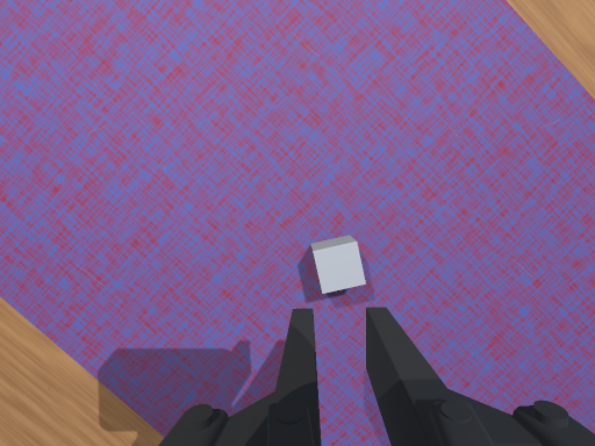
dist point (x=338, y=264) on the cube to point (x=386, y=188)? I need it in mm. 57mm.
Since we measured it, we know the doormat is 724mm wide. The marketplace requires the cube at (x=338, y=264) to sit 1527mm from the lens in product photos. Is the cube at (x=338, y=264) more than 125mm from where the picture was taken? Yes.
